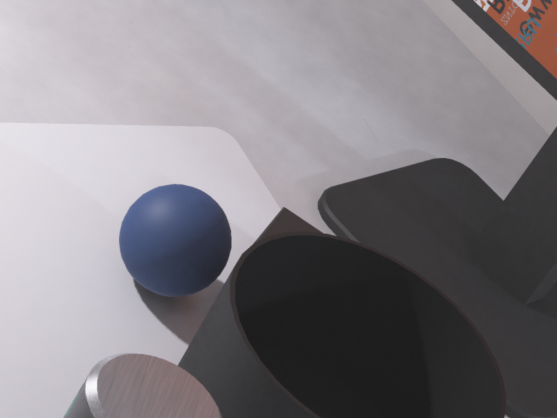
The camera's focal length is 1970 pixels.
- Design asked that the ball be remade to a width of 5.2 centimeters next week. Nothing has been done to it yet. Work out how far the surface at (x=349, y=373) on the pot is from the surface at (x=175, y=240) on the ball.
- 14.1 centimeters.
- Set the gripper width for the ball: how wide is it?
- 6.6 centimeters.
